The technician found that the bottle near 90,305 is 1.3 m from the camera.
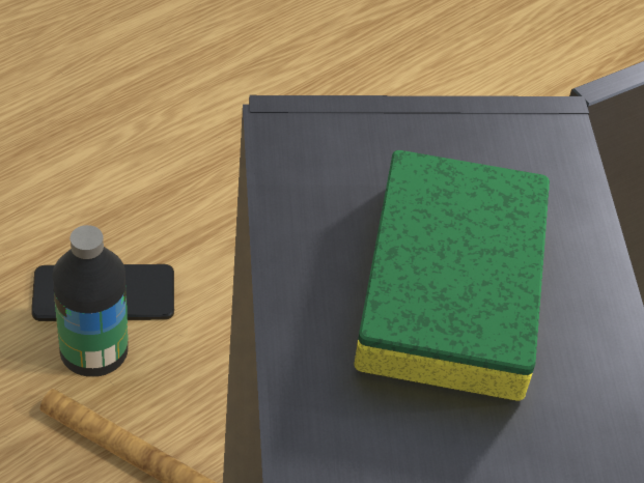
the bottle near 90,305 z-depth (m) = 1.3
